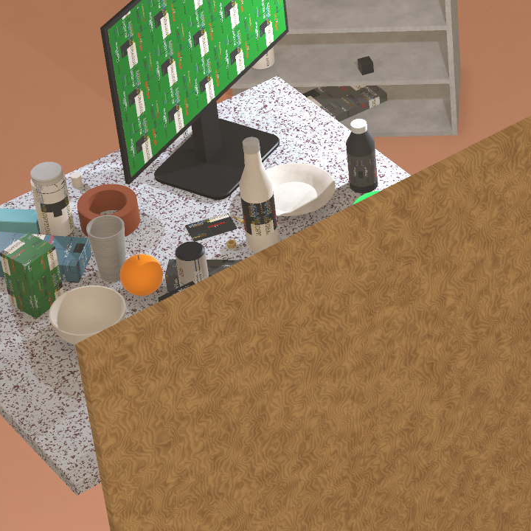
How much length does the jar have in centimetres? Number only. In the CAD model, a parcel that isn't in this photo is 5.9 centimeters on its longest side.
14

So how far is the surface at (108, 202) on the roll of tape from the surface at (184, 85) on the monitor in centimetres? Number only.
27

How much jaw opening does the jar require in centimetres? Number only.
6

